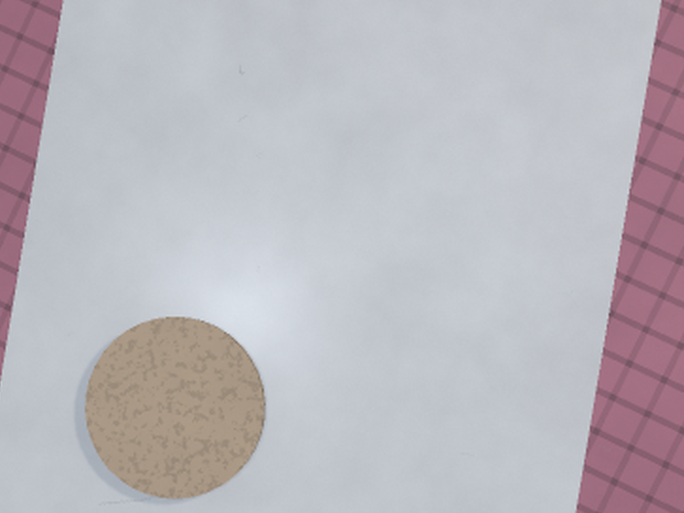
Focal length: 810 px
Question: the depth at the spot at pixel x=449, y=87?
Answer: It's 39.2 centimetres away.

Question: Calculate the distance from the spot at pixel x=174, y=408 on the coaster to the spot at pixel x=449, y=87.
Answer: That's roughly 20.1 centimetres.

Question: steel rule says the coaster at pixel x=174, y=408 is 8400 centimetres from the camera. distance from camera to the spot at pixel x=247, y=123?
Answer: 39.7 centimetres, roughly.

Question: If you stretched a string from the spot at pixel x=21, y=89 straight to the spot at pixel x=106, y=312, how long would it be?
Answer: Around 11.8 centimetres, point to point.

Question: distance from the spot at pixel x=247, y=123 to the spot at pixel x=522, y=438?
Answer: About 19.9 centimetres, straight-line.

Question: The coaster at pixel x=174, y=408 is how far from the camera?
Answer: I think there's been a mix-up: it looks like 38.2 centimetres, not 8400 centimetres.

